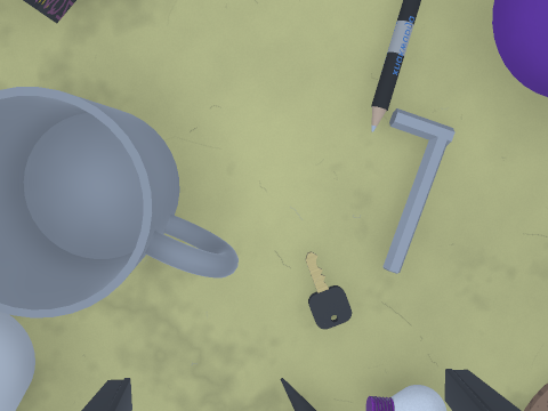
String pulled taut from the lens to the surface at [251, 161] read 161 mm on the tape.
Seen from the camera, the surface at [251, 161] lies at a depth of 161 mm.
